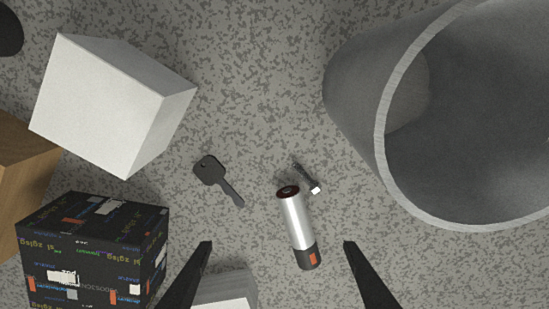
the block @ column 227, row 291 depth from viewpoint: 221 mm.
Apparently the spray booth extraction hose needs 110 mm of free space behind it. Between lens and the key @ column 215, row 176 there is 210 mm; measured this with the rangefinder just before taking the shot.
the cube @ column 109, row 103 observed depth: 137 mm.
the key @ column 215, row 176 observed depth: 210 mm.
